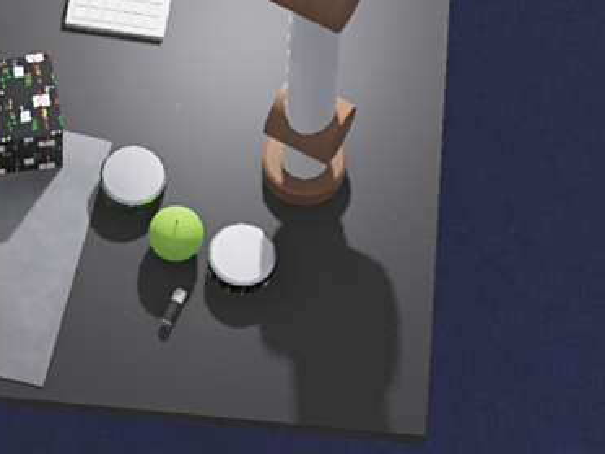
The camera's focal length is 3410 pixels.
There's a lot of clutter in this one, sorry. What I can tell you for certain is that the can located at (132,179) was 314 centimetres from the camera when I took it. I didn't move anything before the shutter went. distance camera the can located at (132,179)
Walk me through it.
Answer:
Depth ≈ 314.0 cm (given)
No estimate is needed, so the answer is 314.0 cm.
